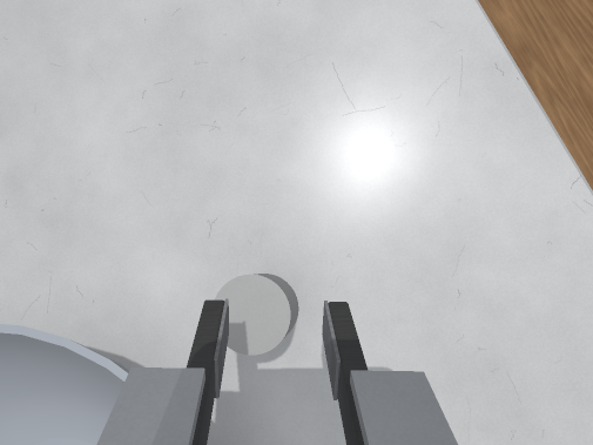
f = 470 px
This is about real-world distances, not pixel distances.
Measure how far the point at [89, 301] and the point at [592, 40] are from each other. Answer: approx. 87.2 cm
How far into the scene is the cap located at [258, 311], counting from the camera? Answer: approx. 17.3 cm
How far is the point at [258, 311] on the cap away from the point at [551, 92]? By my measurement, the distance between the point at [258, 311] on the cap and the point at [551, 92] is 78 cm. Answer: 78 cm
